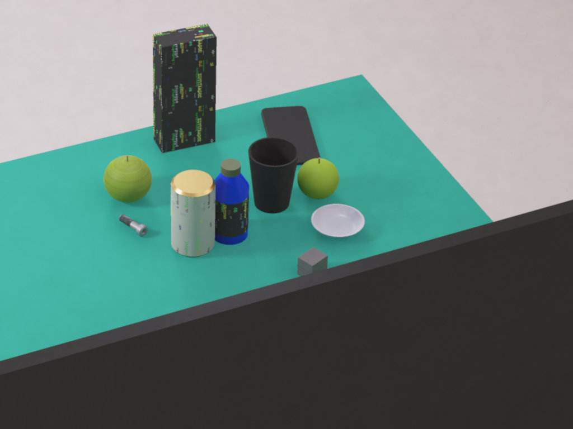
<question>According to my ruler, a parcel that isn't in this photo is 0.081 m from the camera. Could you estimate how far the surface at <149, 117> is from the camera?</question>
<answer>4.84 m</answer>
